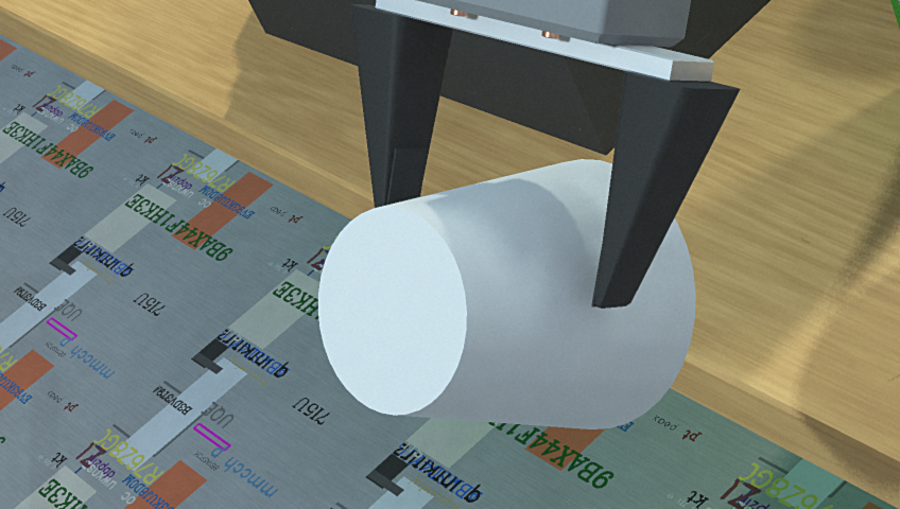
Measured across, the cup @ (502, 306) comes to 7 centimeters.
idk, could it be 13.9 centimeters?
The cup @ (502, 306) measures 7 centimeters across.
